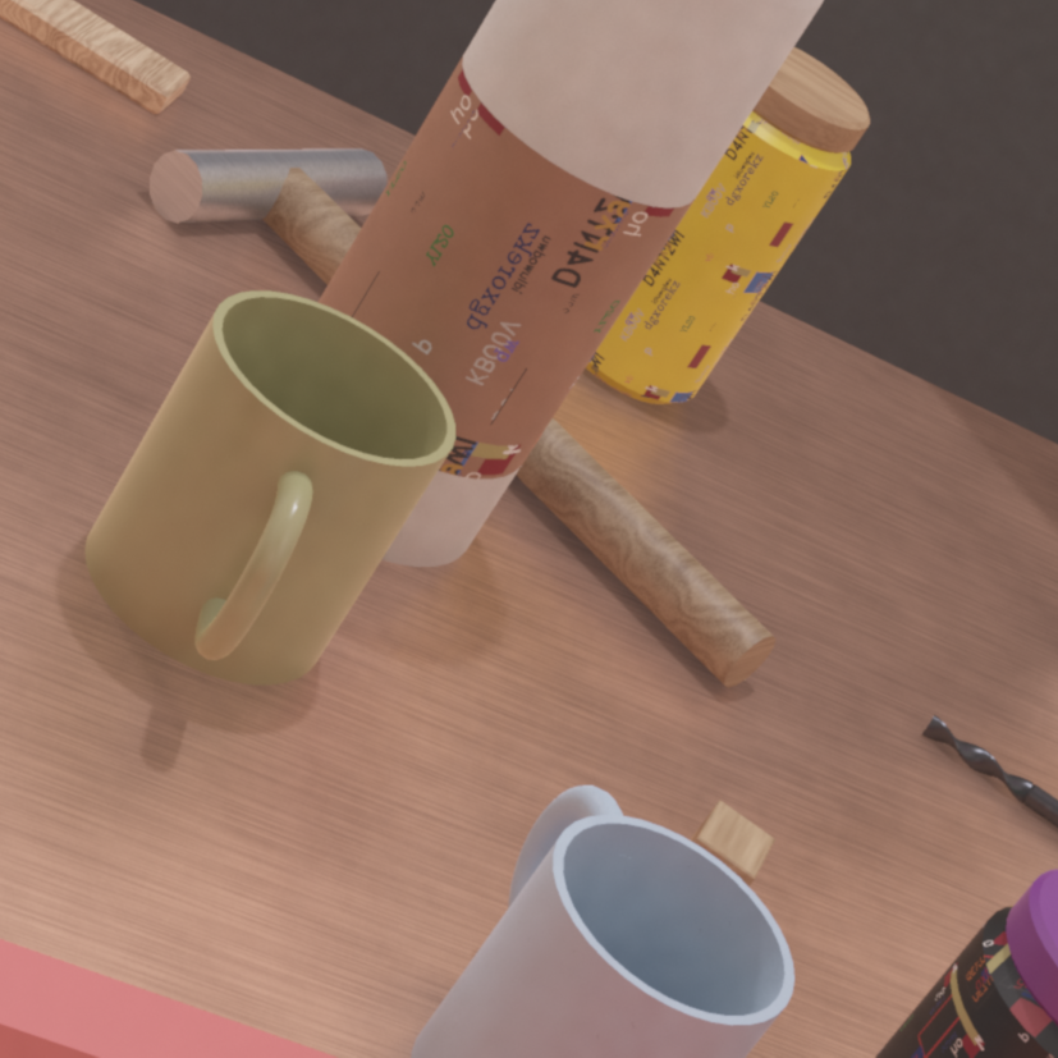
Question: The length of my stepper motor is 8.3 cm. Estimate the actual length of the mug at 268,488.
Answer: 11.9 cm.

